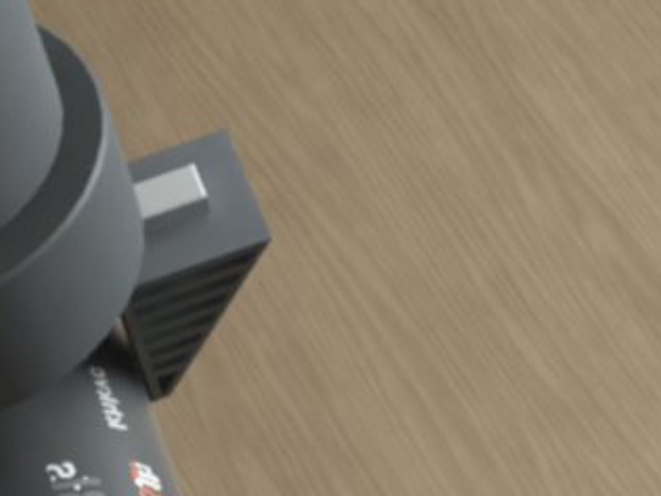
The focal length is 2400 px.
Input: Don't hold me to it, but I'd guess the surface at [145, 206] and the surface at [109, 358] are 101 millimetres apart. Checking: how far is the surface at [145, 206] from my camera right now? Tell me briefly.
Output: It's roughly 508 millimetres from the lens.
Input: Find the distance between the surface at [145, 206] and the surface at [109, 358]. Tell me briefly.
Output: 45 millimetres or so.
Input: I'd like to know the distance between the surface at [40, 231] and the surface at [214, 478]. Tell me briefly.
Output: Roughly 1234 millimetres in a straight line.
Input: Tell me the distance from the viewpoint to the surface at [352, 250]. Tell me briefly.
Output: 1773 millimetres or so.
